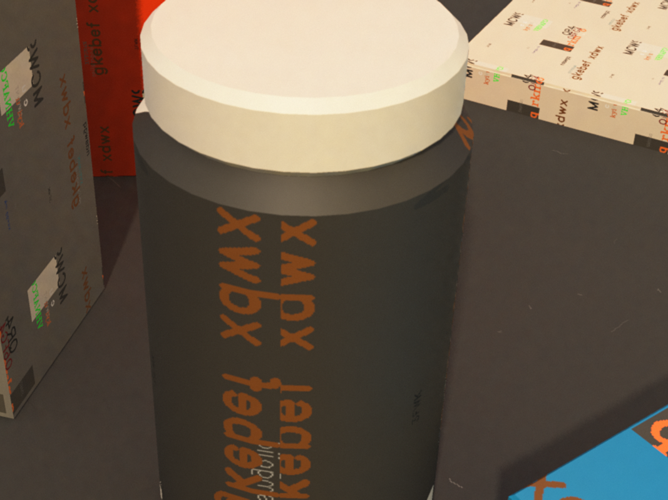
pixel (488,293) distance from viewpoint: 0.374 m
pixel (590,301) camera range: 0.373 m
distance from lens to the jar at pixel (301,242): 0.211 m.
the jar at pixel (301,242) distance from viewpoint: 0.211 m
